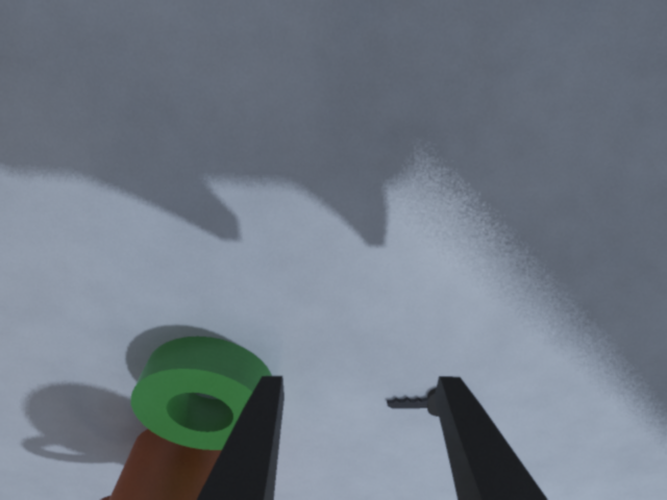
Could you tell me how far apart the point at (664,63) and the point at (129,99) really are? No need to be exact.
16 centimetres
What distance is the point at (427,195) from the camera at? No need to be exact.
15 centimetres
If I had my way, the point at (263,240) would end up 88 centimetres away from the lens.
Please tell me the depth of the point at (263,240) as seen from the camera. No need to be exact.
16 centimetres
